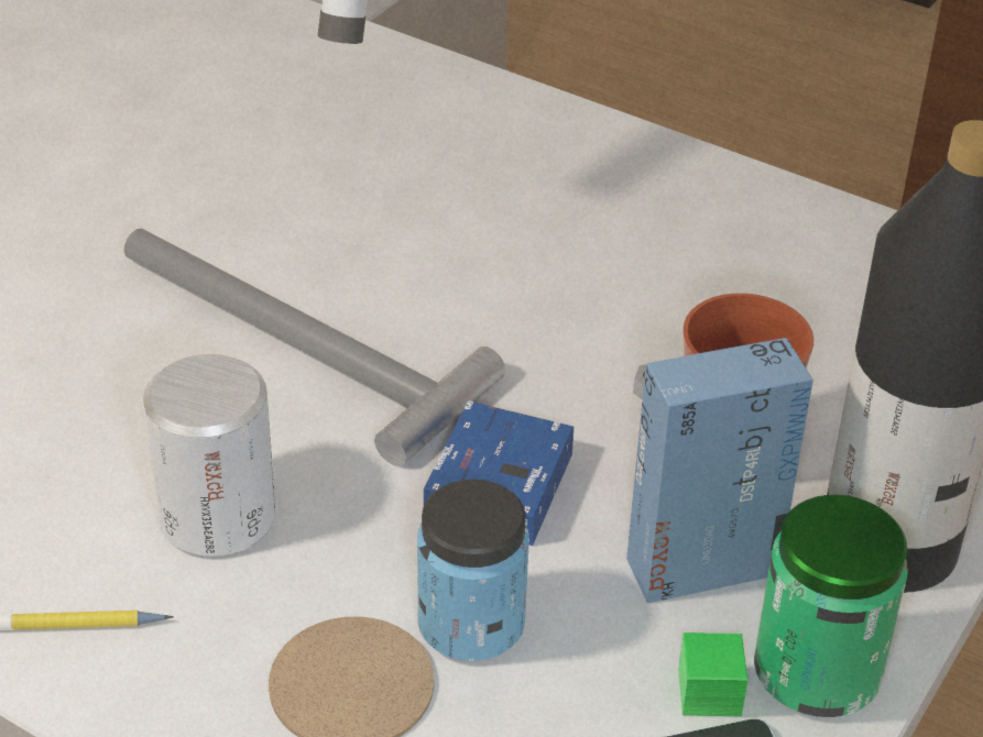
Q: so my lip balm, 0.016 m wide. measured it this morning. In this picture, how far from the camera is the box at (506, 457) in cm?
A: 120 cm from the camera.
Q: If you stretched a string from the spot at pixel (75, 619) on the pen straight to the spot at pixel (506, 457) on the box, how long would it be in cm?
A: About 28.7 cm apart.
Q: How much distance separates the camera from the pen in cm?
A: 111.1 cm from the camera.
